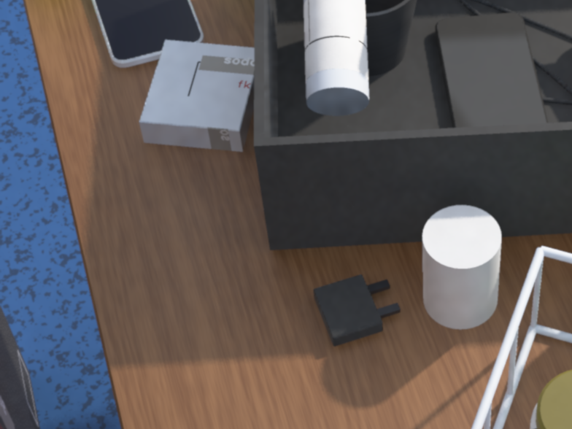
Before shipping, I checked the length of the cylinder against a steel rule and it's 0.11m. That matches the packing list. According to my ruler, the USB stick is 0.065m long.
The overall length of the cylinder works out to 0.11m.
